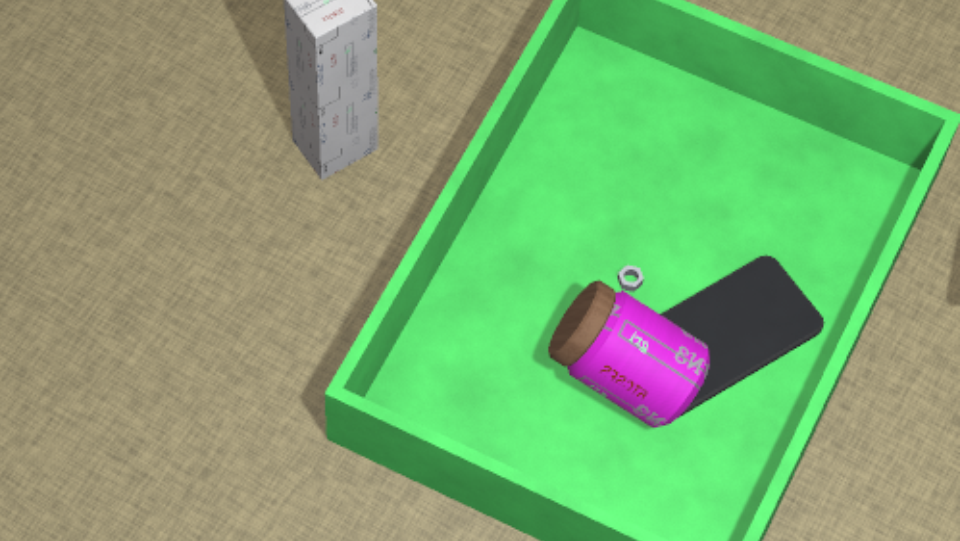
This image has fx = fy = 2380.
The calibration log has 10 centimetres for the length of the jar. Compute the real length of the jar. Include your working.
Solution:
Actual size = 10.0 cm (from the question)
No estimate is needed, so the answer is 10.0 cm.
